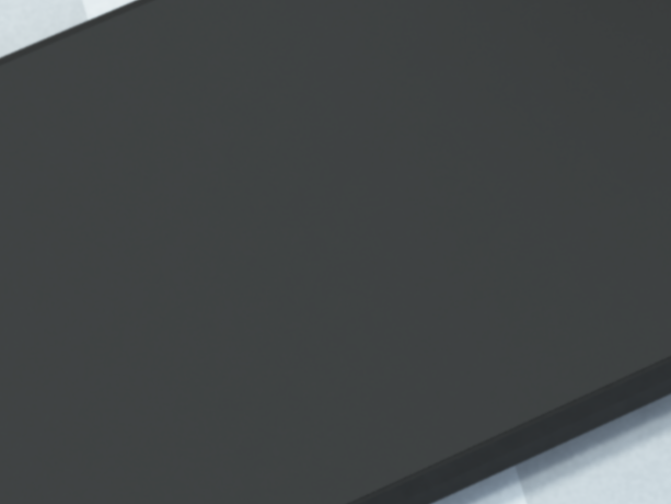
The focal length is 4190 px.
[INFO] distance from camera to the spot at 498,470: 50.8cm.
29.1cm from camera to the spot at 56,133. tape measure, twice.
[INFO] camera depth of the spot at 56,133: 29.1cm.
